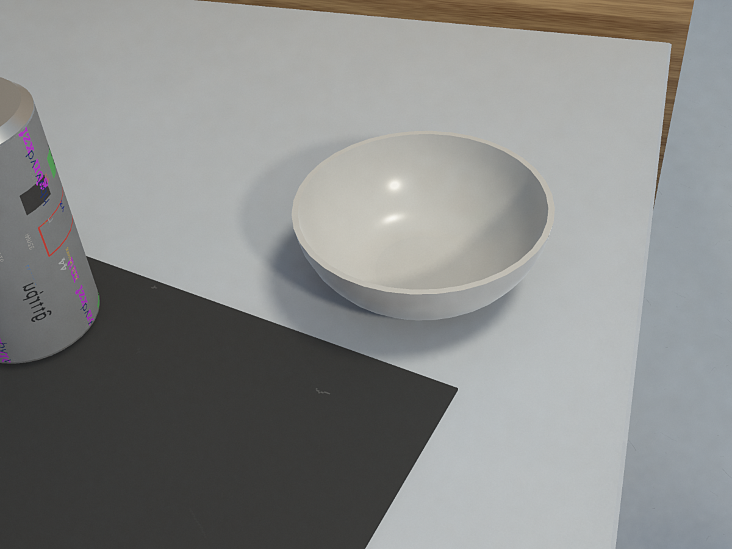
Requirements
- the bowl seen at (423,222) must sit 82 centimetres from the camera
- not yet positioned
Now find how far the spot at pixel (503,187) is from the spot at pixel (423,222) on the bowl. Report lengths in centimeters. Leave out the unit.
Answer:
5
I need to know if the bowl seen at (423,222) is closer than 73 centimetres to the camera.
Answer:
Yes
